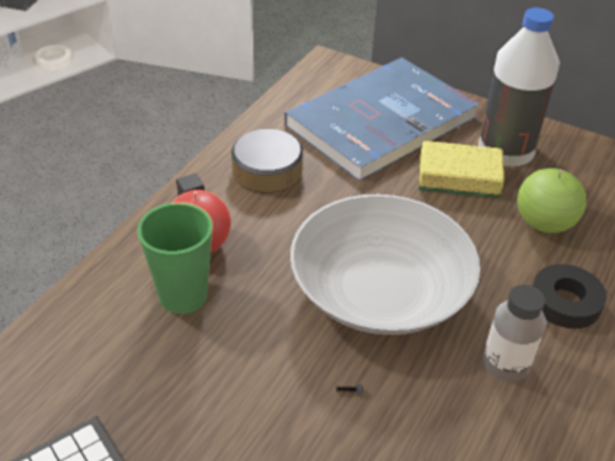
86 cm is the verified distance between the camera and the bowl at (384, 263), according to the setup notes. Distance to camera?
86 cm, going by the figure you gave.
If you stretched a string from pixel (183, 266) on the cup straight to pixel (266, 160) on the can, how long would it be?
I get 22.5 cm.
